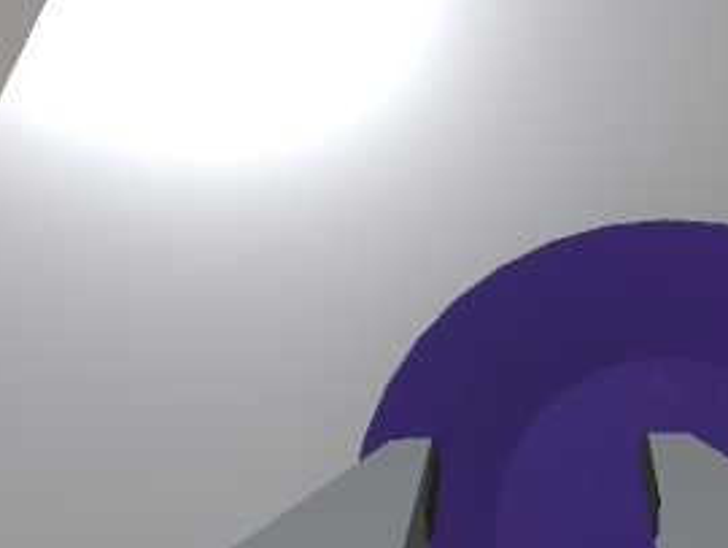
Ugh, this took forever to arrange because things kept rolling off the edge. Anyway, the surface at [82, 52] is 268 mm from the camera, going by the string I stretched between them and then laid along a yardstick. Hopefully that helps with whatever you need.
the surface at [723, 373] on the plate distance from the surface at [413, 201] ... 90 mm
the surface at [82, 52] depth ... 268 mm
